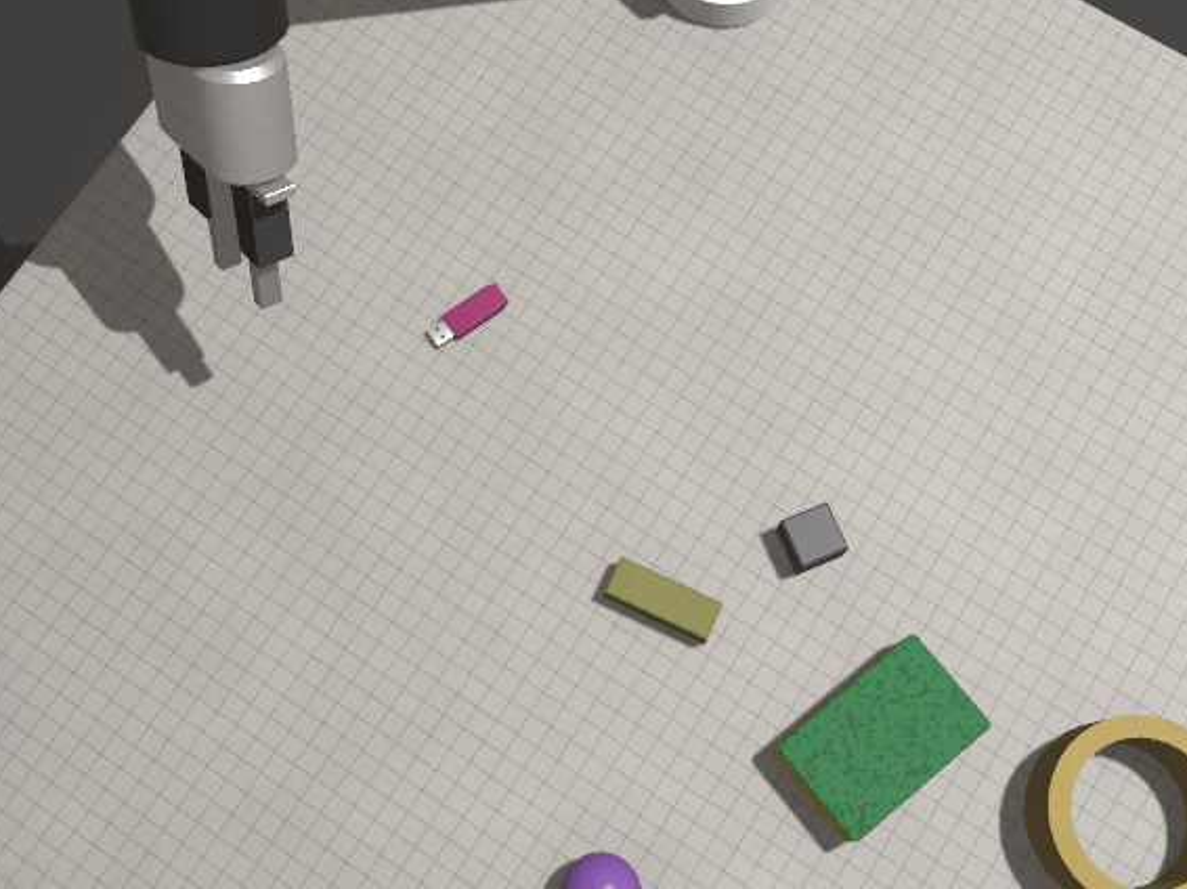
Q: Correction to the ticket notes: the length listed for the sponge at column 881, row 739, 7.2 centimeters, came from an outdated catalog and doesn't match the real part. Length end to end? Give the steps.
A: Depth: about 82.5 cm
Edge pixels: (809, 800), (951, 679)
Apparent span = sqrt((951 - 809)^2 + (800 - 679)^2) = 187 px
Focal length: about 1570 px
Real span = depth * apparent span / focal length = 82.5 * 187 / 1570 = 9.8 cm
